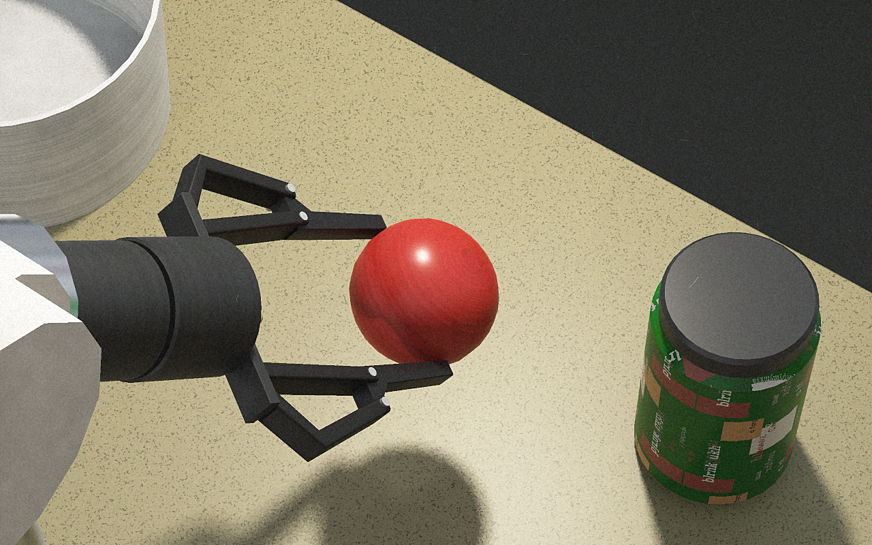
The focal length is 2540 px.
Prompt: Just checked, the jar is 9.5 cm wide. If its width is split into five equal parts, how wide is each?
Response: It works out to 1.9 cm.

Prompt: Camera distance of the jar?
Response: The camera is 141.2 cm from the jar.

